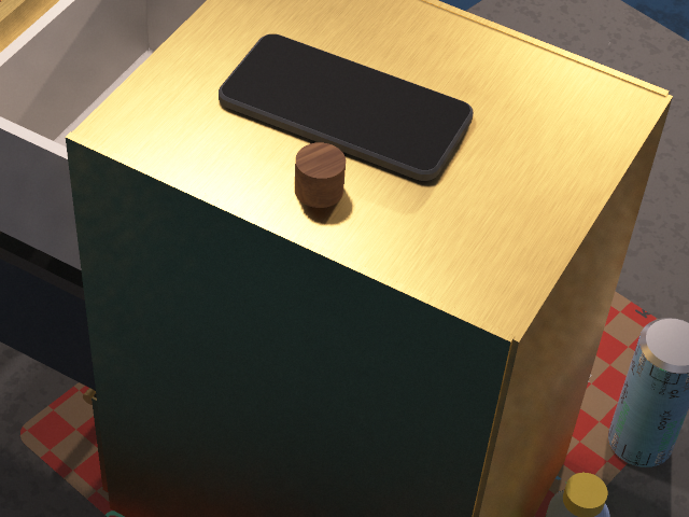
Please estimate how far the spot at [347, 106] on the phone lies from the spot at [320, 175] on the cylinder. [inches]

3 inches

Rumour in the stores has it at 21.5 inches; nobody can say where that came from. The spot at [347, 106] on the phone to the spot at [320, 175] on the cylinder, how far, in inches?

3 inches

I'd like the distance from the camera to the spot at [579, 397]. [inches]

43.6 inches

